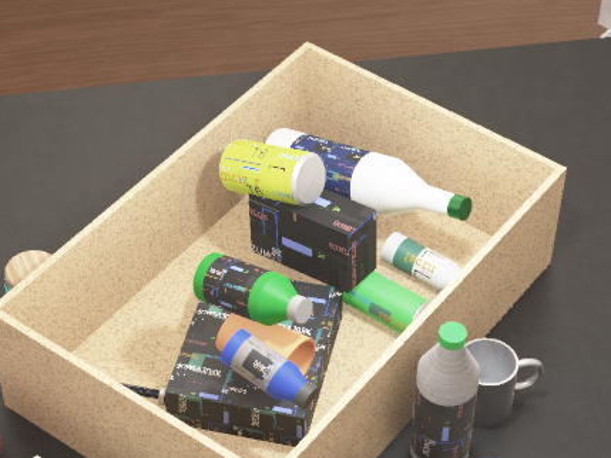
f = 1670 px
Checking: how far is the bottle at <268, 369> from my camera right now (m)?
1.84
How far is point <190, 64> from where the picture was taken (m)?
3.7
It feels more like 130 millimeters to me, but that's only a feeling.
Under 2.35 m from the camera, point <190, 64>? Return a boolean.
False
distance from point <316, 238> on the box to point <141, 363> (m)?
0.26
